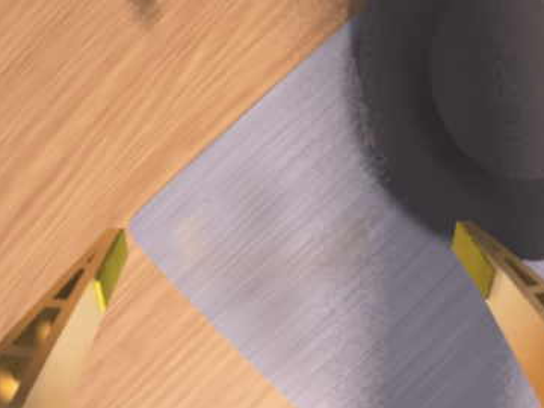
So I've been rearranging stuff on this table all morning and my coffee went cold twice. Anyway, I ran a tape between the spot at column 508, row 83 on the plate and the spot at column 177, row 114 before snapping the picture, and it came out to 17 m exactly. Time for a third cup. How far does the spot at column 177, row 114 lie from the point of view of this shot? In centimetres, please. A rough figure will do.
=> 22 cm, roughly.
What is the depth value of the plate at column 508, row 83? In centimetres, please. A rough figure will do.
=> About 22 cm from the camera.
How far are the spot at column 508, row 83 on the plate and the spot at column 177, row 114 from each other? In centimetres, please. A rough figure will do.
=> Roughly 17 cm. The 17 m figure must have the wrong number or unit.
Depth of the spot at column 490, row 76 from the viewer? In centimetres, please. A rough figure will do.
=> Close to 22 cm.
